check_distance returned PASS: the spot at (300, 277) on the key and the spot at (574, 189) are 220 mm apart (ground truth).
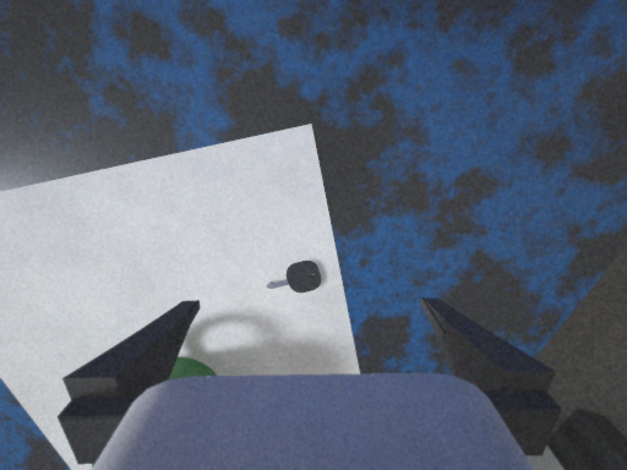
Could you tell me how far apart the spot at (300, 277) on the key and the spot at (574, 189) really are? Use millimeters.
220

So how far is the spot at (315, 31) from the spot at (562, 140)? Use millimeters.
187

